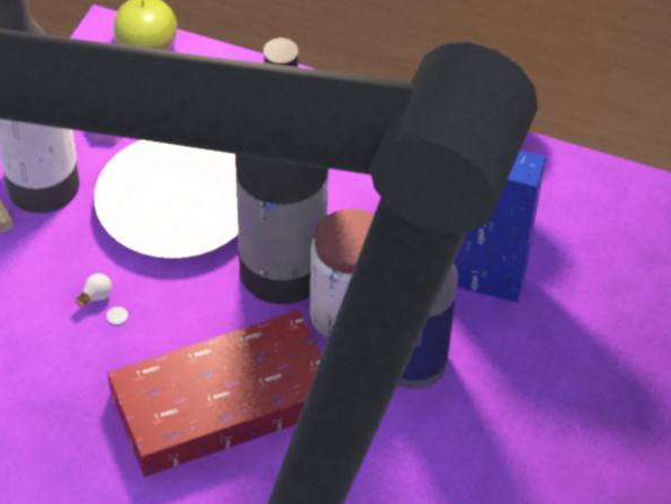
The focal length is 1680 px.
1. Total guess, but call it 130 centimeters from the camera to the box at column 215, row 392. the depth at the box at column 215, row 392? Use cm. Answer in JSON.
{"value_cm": 156.9}
